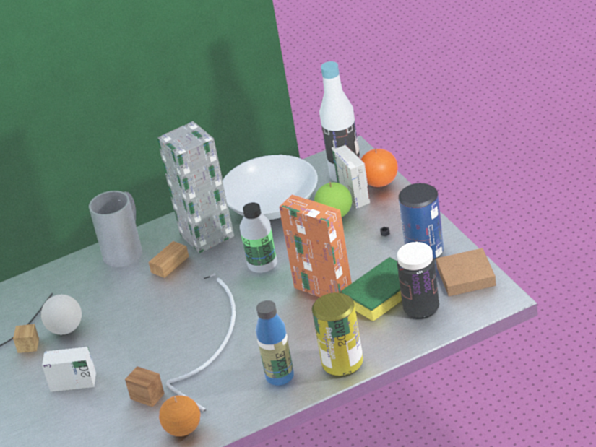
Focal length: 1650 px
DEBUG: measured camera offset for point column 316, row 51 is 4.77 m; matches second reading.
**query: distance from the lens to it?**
4.77 m

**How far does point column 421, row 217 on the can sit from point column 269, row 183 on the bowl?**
0.4 m

